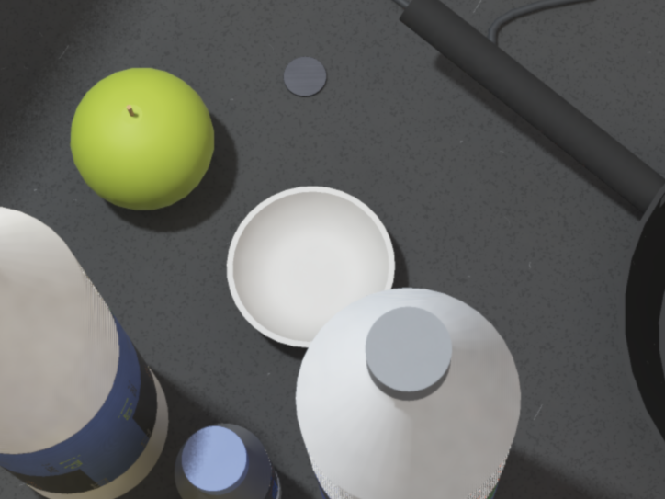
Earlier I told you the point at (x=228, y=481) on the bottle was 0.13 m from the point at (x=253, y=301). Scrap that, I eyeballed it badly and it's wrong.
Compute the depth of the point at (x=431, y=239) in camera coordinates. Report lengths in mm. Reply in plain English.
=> The depth of the point at (x=431, y=239) is 888 mm.
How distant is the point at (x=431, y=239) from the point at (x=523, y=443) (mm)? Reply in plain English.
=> Straight-line distance, the point at (x=523, y=443) to the point at (x=431, y=239): 124 mm.
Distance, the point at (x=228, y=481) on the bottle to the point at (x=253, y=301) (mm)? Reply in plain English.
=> The Euclidean distance from the point at (x=228, y=481) on the bottle to the point at (x=253, y=301) measures 148 mm.
